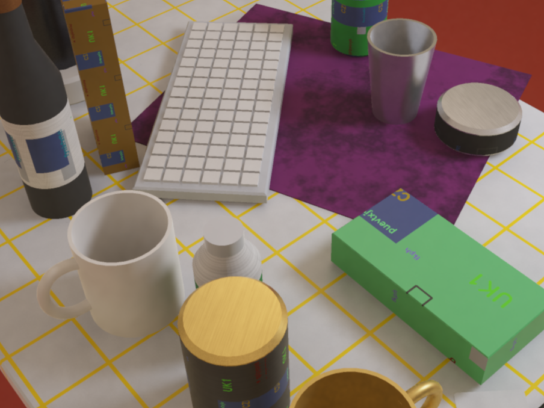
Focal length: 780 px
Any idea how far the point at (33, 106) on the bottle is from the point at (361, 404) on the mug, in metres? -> 0.359 m.
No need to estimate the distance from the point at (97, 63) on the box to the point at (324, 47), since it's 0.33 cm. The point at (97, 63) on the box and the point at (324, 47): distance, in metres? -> It looks closer to 0.329 m, so I'd double-check that 0.33 cm.
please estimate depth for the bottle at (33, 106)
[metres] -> 0.656 m.
